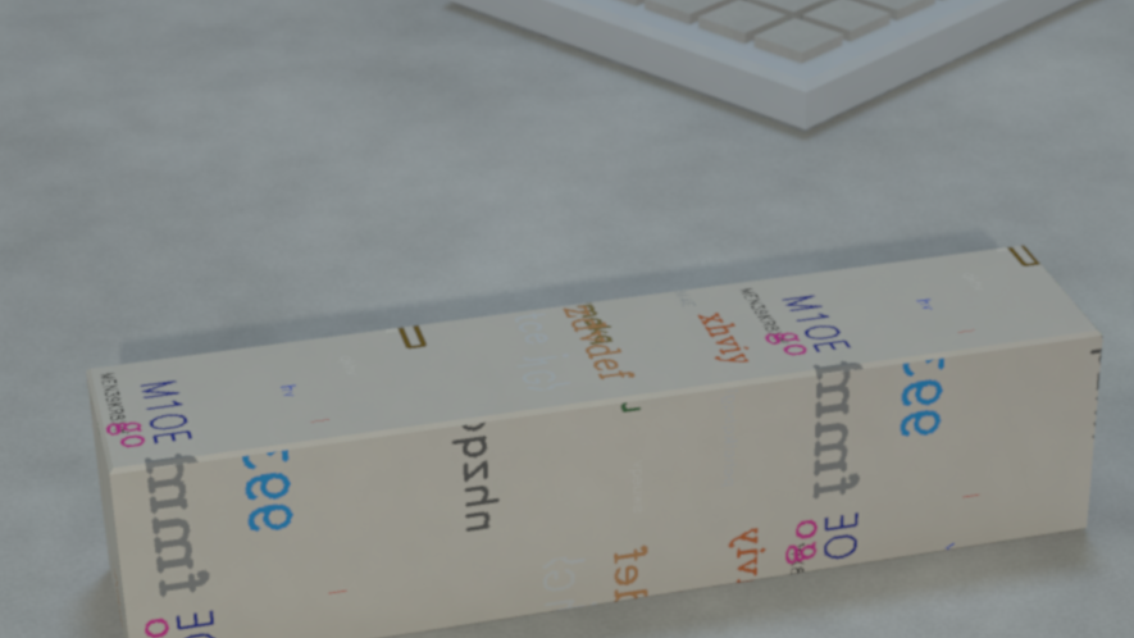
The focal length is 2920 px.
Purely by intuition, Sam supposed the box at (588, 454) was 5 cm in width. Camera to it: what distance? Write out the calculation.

True size ≈ 5.7 cm
Edge pixels: (586, 304), (625, 600)
Size in pixels = √((625 - 586)² + (600 - 304)²) = 299 px
Depth = focal length · true size / size in pixels = 2920 · 5.7 / 299 = 55.7 cm
